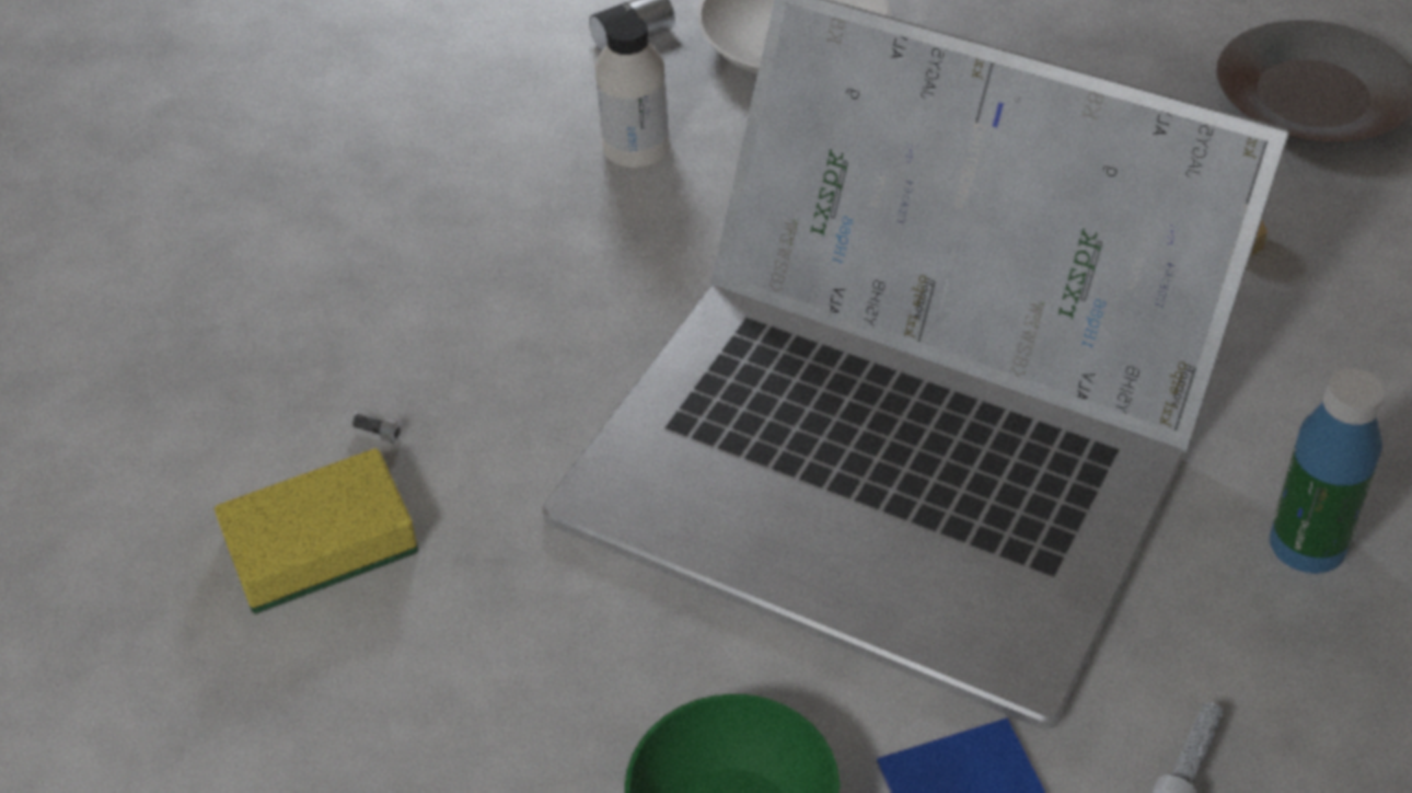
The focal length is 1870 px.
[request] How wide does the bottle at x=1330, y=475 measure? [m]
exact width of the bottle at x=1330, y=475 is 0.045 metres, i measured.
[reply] 0.045
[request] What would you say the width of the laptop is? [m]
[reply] 0.339
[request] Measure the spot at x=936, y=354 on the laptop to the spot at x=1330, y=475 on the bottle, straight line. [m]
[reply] 0.277
